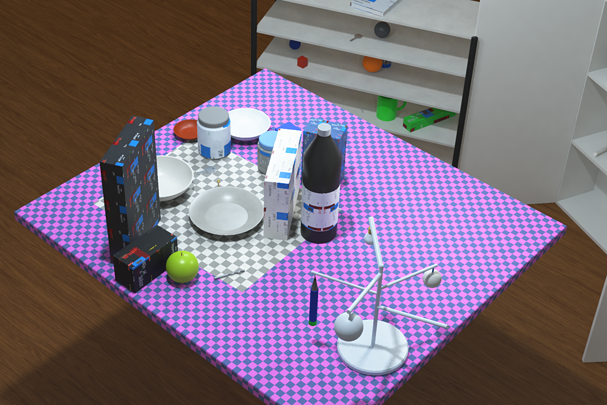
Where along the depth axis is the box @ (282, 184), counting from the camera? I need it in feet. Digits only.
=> 8
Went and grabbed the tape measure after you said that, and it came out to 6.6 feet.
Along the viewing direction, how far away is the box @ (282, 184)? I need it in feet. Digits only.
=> 6.6
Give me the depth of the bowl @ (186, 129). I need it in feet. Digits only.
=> 7.8
